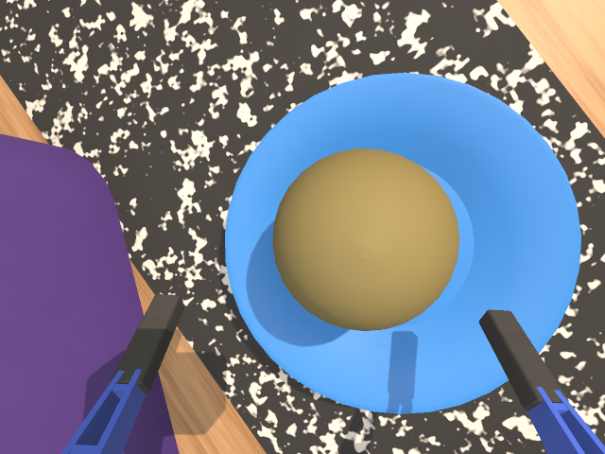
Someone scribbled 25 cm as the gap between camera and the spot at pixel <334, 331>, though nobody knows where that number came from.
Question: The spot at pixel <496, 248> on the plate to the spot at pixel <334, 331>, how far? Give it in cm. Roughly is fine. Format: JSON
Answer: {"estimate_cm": 9}

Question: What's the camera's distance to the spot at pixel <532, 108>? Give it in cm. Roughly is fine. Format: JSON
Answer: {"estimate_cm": 13}

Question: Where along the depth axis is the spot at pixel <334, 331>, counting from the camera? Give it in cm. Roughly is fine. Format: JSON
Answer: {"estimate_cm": 14}

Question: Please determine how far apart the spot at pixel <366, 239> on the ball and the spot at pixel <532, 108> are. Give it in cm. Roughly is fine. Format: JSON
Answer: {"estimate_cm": 12}

